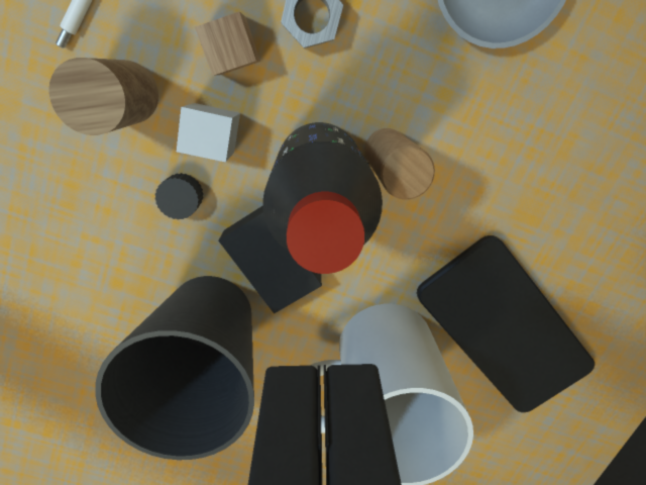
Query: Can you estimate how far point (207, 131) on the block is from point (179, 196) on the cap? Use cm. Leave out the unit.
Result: 5.3
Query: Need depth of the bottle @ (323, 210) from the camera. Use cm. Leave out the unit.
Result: 17.4
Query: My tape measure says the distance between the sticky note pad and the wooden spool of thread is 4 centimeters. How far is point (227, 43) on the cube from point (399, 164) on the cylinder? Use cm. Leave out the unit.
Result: 12
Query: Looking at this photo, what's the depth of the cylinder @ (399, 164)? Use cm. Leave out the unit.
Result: 23.7
